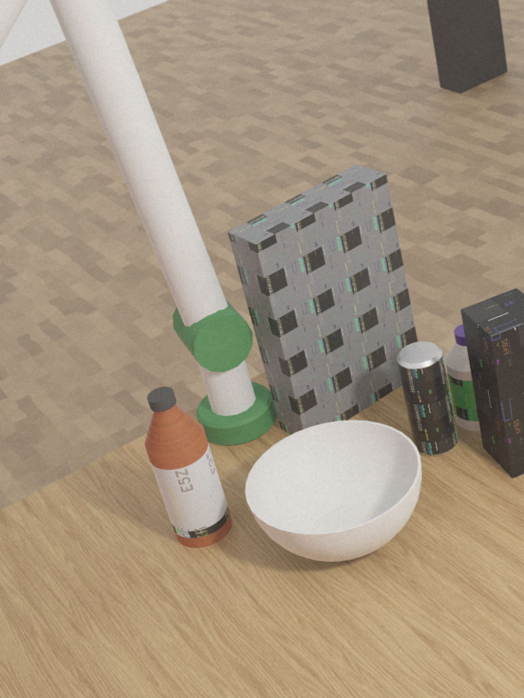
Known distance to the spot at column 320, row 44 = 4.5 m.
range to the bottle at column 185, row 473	1.2 m
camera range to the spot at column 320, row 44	4.5 m
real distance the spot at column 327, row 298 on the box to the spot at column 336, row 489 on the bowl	0.2 m
